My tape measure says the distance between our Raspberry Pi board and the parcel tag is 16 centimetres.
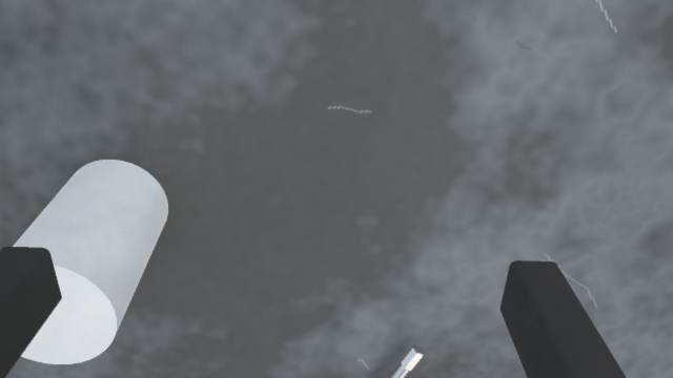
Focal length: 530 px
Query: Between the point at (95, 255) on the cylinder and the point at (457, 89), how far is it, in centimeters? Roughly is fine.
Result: It comes to 12 centimetres.
